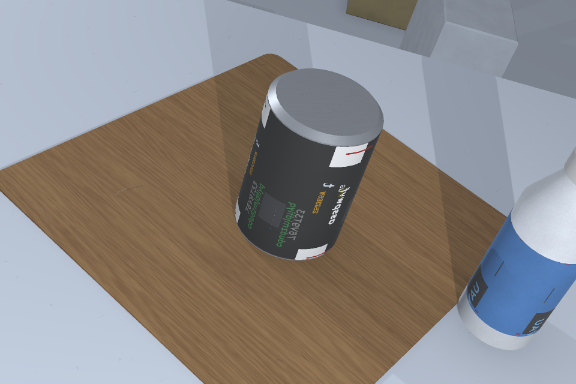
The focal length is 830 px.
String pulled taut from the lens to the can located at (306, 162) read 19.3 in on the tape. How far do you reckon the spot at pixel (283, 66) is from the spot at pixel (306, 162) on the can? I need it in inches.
9.7 in
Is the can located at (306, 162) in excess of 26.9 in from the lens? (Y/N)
N
